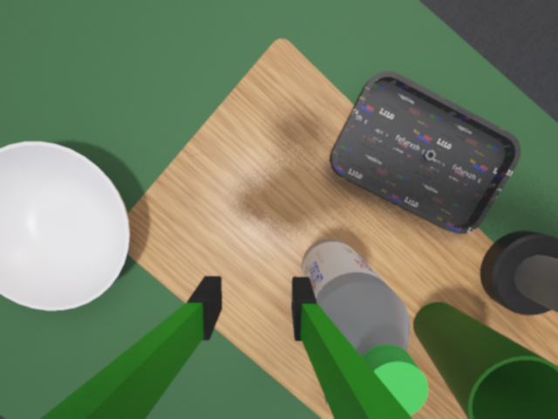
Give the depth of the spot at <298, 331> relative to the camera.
The spot at <298, 331> sits about 11 cm away.
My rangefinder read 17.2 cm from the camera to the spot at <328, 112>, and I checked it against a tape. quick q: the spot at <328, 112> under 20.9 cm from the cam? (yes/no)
yes
